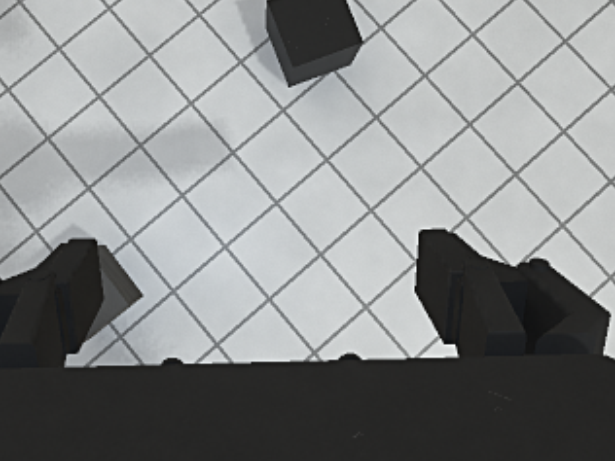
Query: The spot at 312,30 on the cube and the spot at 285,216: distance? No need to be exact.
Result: Measured in 3D, the distance from the spot at 312,30 on the cube to the spot at 285,216 is 11 cm.
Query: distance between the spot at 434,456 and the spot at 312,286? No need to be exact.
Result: A string stretched from the spot at 434,456 to the spot at 312,286 would measure 26 cm.
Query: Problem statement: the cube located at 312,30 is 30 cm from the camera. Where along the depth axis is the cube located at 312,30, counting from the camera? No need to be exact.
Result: The camera depth at the cube located at 312,30 is 30 cm.
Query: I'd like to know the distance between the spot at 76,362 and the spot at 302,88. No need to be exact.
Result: The spot at 76,362 and the spot at 302,88 are 22 cm apart.
